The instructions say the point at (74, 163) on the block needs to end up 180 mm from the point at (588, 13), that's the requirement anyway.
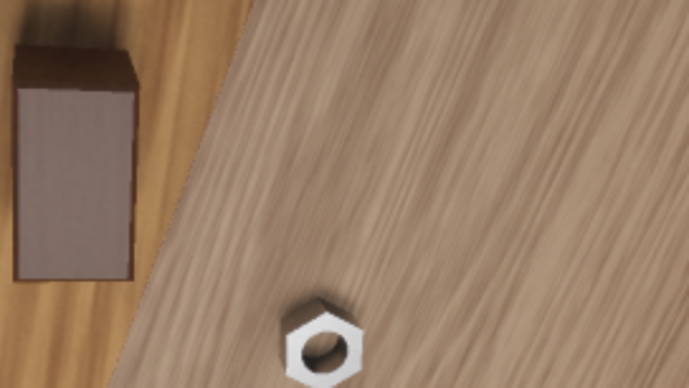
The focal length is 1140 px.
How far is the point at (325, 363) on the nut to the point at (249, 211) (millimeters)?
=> 45
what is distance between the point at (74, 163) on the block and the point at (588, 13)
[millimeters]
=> 133
